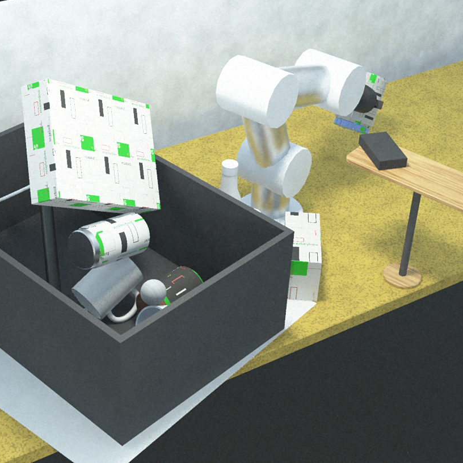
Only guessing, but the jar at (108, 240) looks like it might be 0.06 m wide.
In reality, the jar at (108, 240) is 0.07 m wide.
